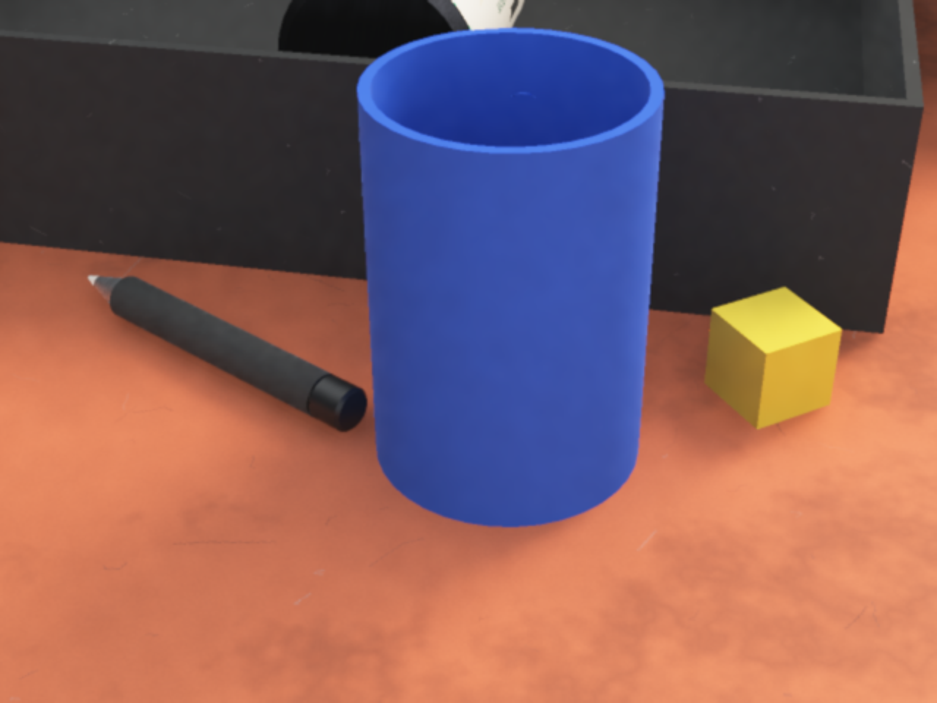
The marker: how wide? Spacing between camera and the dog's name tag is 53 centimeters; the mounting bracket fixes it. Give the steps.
Depth ≈ 42.9 cm
Edge pixels: (215, 367), (236, 326)
Apparent size = √((236 - 215)² + (367 - 326)²) = 46 px
Focal length ≈ 1480 px
Physical size = depth · apparent size / focal length = 42.9 · 46 / 1480 = 1.3 cm
